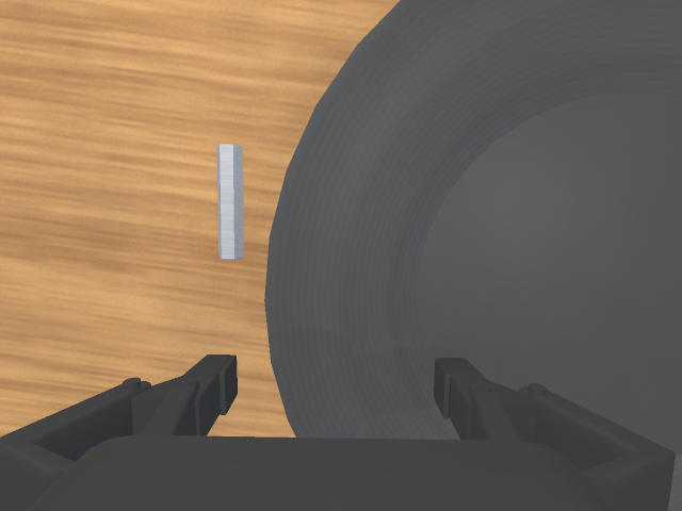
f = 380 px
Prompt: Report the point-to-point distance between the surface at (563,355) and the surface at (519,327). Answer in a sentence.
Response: Measured in 3D, the distance from the surface at (563,355) to the surface at (519,327) is 2.1 cm.

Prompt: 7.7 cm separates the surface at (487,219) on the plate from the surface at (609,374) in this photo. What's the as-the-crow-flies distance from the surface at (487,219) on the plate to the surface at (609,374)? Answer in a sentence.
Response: As the crow flies, the surface at (487,219) on the plate to the surface at (609,374) is 7.7 cm.

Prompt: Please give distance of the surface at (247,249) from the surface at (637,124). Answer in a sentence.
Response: Measured in 3D, the distance from the surface at (247,249) to the surface at (637,124) is 14.6 cm.

